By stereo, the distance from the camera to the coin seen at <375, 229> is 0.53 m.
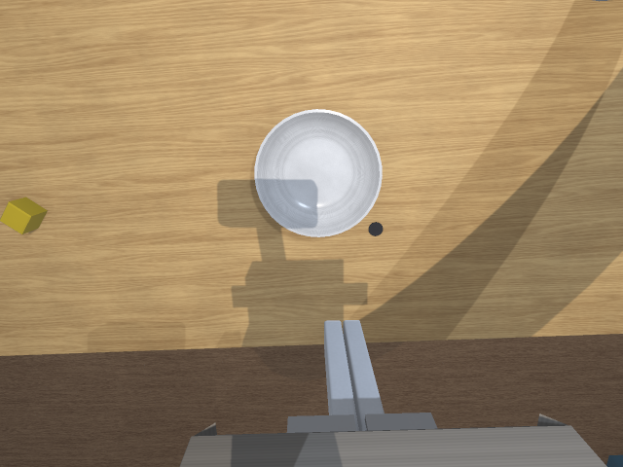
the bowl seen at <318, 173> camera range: 0.504 m
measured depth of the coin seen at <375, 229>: 0.53 m
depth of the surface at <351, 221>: 0.497 m
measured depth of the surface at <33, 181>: 0.524 m
